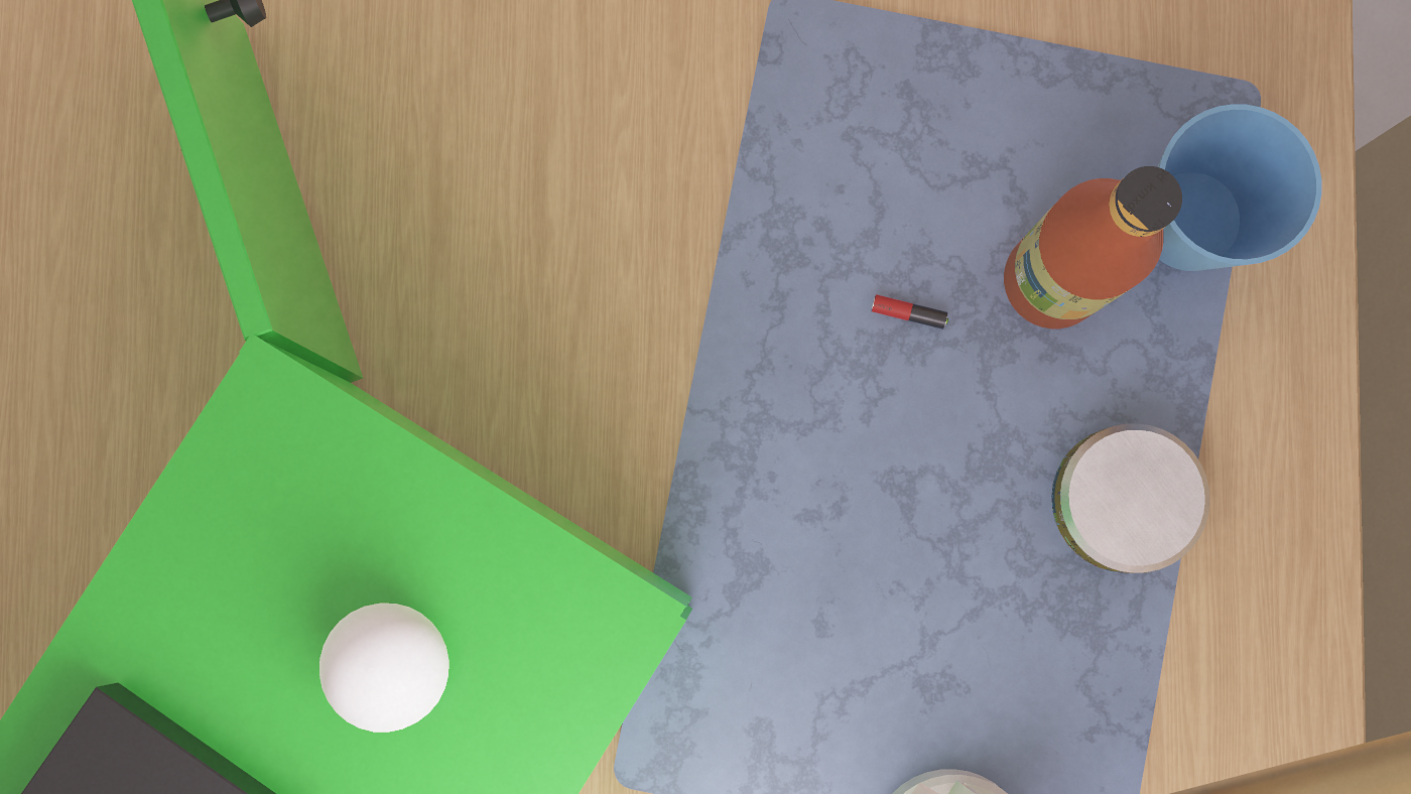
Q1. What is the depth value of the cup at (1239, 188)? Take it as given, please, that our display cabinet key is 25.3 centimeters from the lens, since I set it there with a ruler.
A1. approximately 103 centimeters

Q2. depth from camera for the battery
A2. approximately 102.9 centimeters

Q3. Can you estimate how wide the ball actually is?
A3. approximately 5.5 centimeters

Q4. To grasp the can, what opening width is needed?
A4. approximately 8.8 centimeters

